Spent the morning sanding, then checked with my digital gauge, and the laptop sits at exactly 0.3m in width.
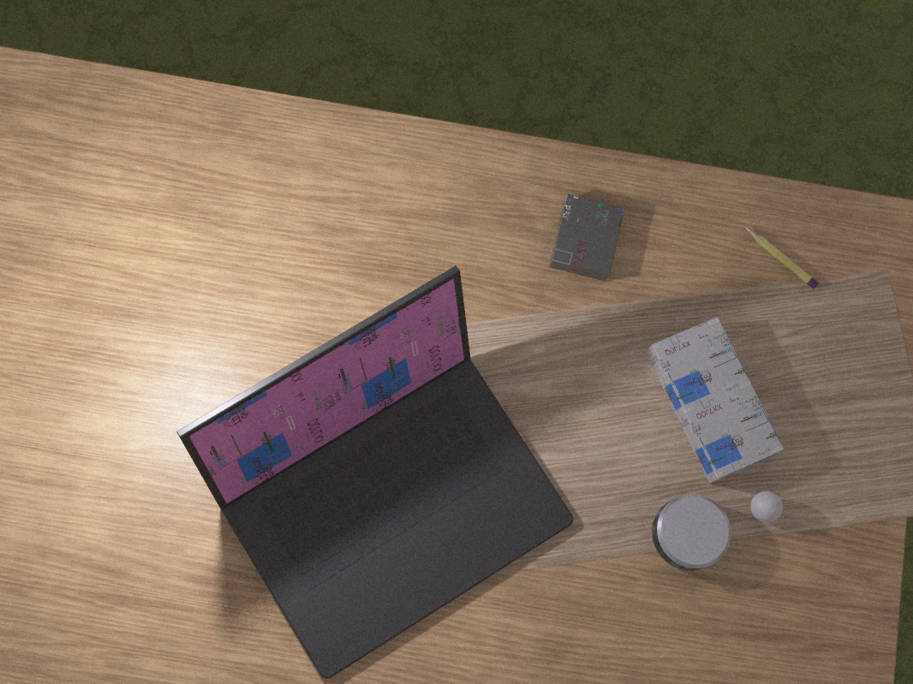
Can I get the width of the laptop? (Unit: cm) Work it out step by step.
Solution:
Physical size ≈ 30.0 cm (from the question)
Answer: 30.0 cm
